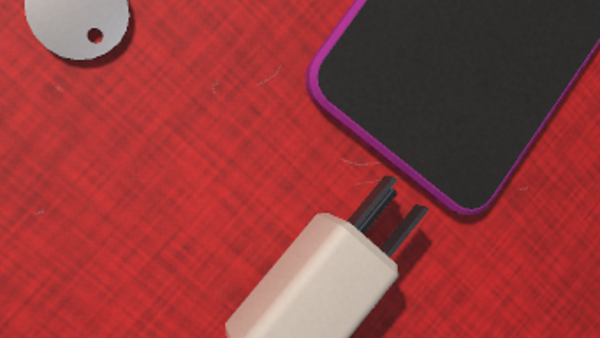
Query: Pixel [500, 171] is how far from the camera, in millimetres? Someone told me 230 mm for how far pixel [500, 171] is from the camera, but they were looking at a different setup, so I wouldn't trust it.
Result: 185
